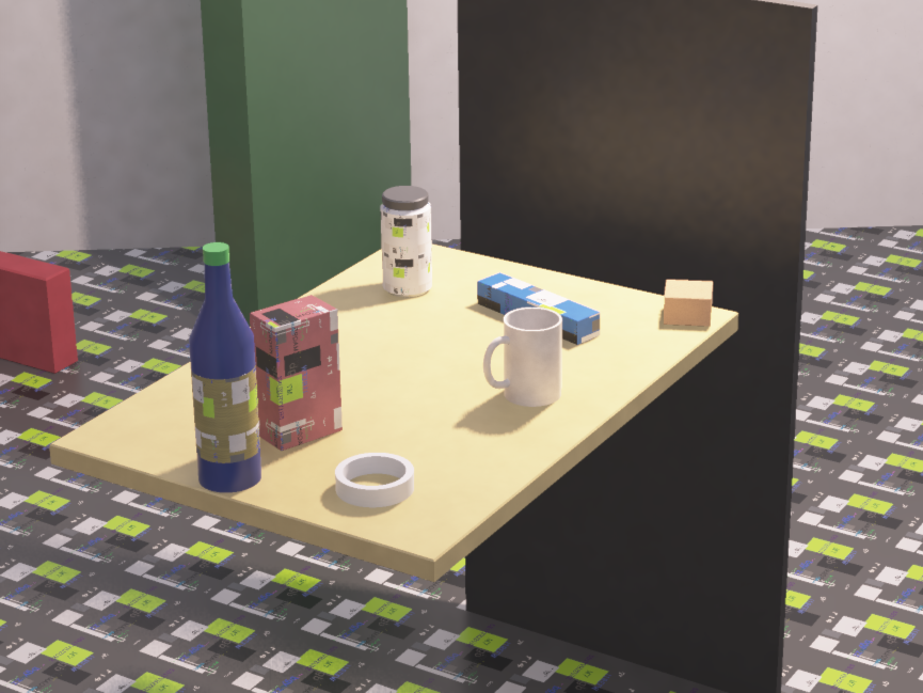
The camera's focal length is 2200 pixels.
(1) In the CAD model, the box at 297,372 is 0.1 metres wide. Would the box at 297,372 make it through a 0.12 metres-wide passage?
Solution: Yes
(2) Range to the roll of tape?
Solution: About 2.5 metres
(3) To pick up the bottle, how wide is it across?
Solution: About 0.07 metres
